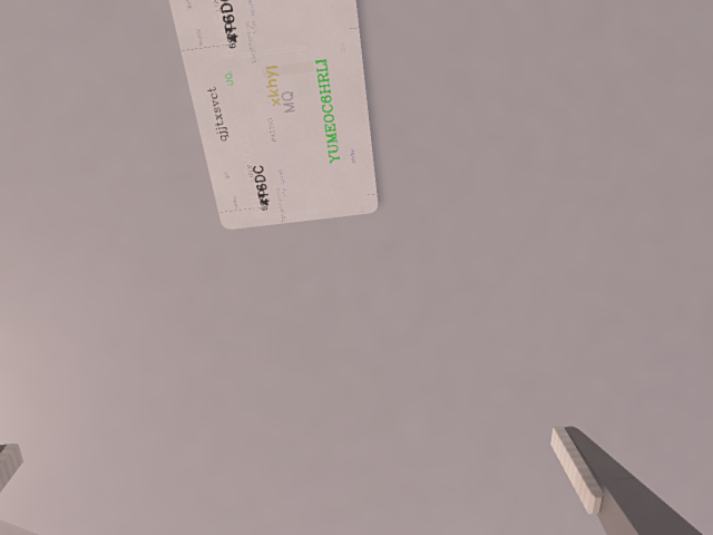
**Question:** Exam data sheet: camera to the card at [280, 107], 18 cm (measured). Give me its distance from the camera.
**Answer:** 18 cm

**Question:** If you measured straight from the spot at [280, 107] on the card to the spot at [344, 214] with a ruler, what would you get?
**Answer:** 4.1 cm

